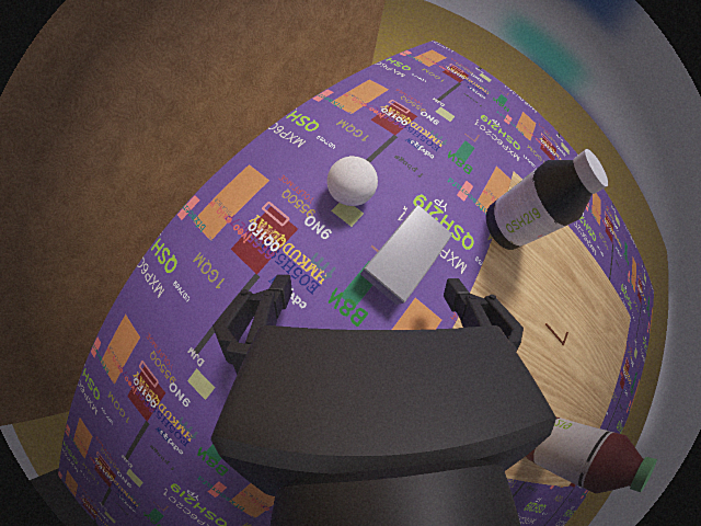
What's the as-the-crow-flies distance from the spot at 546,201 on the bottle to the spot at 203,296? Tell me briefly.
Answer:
Approximately 27.6 cm.
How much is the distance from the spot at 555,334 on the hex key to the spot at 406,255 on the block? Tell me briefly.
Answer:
Around 20.3 cm.
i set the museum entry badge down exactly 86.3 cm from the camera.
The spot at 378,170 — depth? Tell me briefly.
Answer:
Roughly 21 cm.
